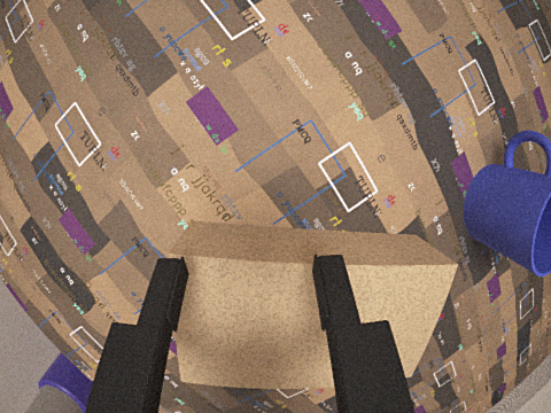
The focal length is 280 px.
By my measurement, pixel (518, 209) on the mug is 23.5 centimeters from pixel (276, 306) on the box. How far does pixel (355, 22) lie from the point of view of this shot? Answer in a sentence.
The z-distance from the camera to pixel (355, 22) is 21.9 centimeters.
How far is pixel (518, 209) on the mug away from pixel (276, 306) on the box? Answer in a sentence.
The 3D distance between pixel (518, 209) on the mug and pixel (276, 306) on the box comes to 23.5 centimeters.
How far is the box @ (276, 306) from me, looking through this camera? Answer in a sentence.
Relative to the camera, the box @ (276, 306) sits at a depth of 19.6 centimeters.
